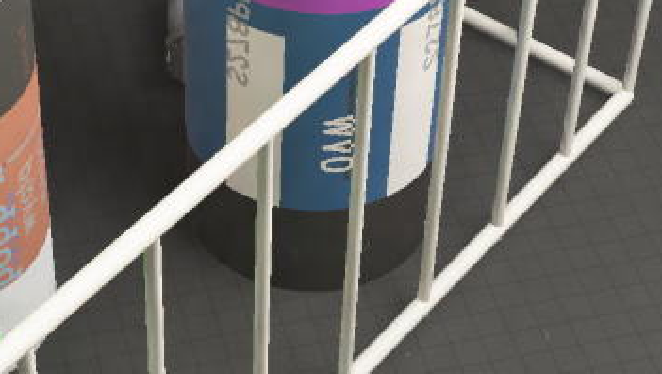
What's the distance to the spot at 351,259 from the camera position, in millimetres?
570 millimeters
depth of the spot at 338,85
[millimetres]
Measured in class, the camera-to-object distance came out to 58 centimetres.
580 millimeters
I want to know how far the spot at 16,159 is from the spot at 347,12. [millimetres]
108 millimeters
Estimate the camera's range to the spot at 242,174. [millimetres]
616 millimeters
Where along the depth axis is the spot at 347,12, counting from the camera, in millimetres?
560 millimeters
